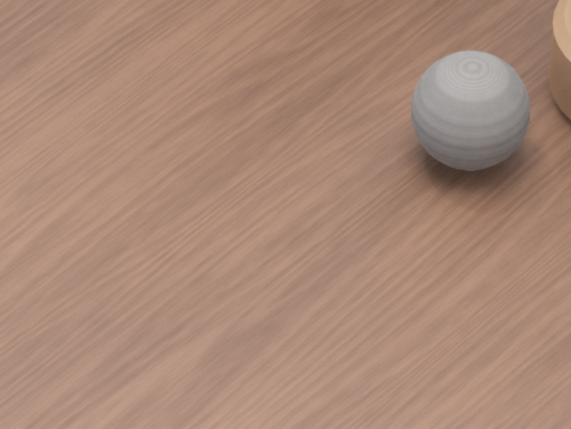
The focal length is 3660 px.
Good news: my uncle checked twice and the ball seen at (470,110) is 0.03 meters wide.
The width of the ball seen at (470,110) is 0.03 meters.
